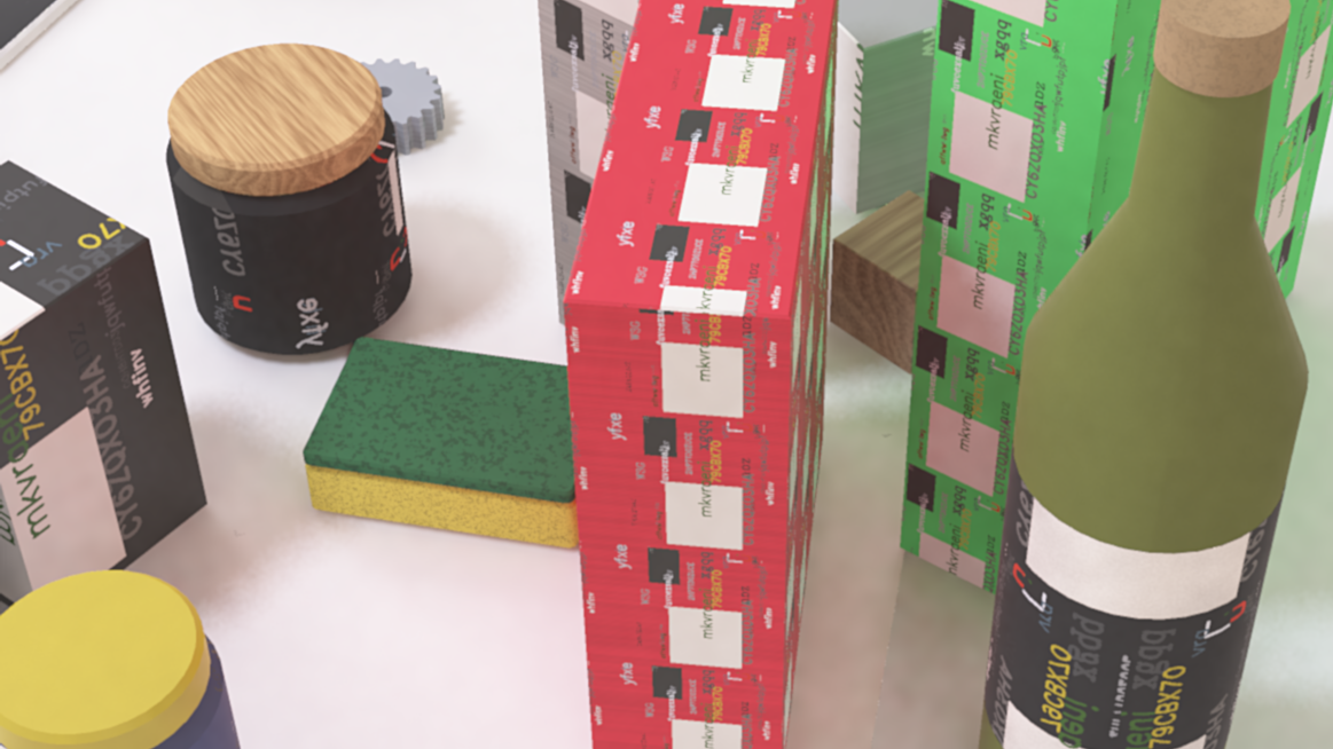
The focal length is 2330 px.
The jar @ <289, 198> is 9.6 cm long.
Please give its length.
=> 9.6 cm.
